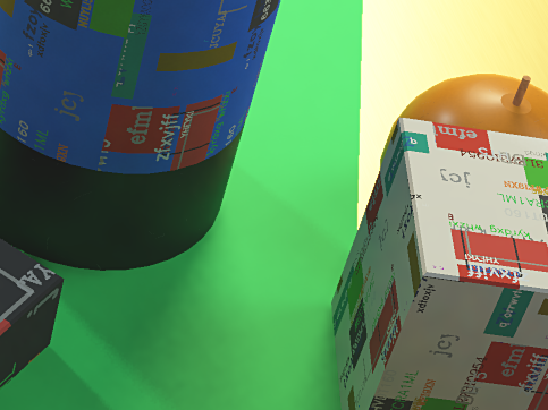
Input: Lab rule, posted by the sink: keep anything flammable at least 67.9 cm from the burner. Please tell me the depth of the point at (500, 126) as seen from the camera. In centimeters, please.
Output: 51.5 centimetres.
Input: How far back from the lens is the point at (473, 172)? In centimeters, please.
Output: 46.7 centimetres.
